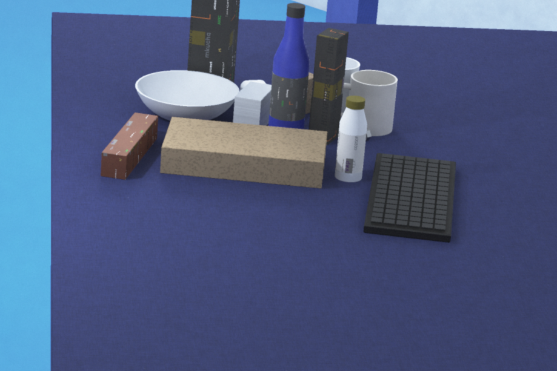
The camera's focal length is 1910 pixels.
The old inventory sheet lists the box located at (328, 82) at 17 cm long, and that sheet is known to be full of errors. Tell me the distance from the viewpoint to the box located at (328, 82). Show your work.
True span ≈ 17.2 cm
Opposite edges: (323, 131), (333, 28)
Span in pixels = √((333 - 323)² + (131 - 28)²) = 103 px
Distance = focal length · true span / span in pixels = 1910 · 17.2 / 103 = 319.0 cm
